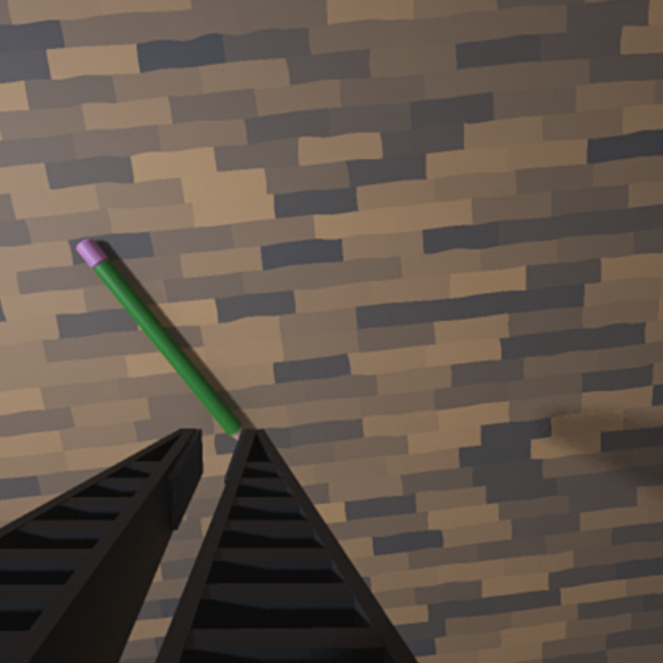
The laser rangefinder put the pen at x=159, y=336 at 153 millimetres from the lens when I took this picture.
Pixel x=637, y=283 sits 165 millimetres from the camera.
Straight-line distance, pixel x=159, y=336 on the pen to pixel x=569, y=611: 204 millimetres.
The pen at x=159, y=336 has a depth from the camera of 153 millimetres.
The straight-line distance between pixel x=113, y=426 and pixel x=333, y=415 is 83 millimetres.
